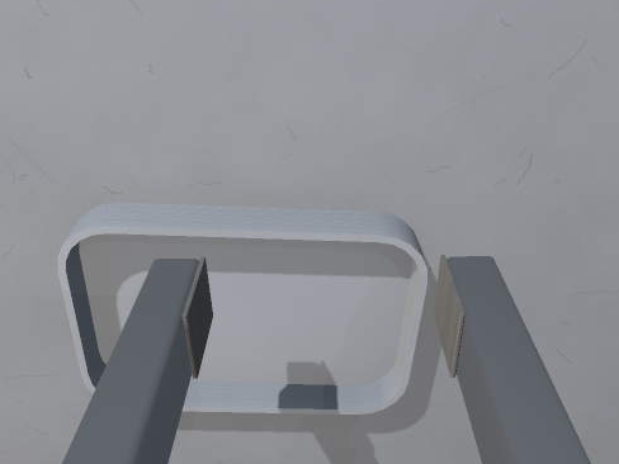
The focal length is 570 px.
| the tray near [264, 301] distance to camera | 8.4 in |
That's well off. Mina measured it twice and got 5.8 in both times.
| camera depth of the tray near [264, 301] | 5.8 in |
